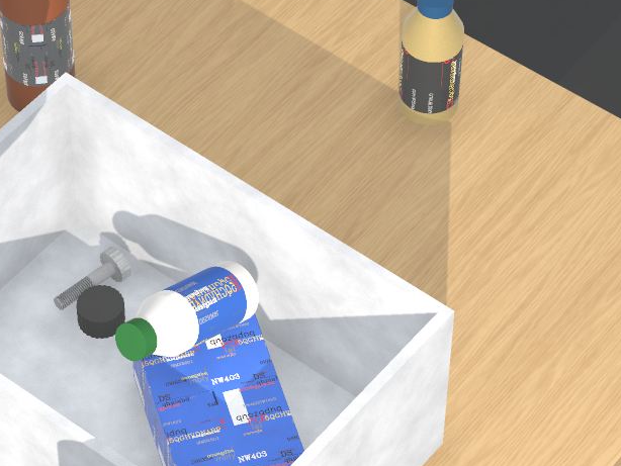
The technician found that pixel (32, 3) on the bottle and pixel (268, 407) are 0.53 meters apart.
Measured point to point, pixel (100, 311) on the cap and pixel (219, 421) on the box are 0.23 meters apart.
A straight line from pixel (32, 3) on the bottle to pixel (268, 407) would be 0.53 meters long.
